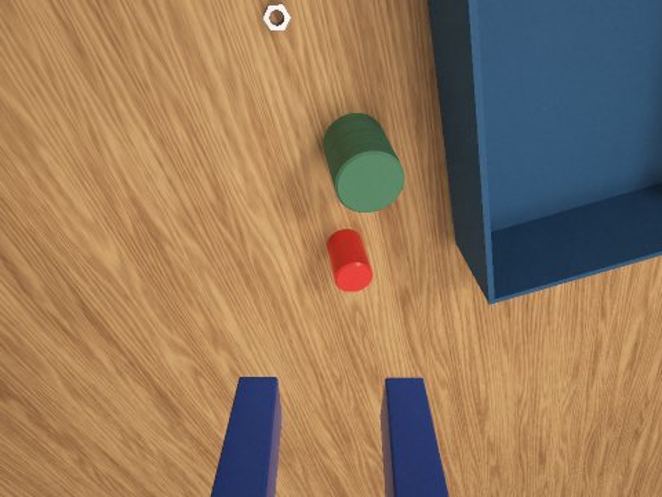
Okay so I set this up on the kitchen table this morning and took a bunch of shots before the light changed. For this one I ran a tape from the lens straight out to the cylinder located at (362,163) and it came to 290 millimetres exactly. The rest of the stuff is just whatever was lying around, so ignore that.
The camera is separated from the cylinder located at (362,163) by 290 millimetres.
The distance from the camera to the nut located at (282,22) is 286 millimetres.
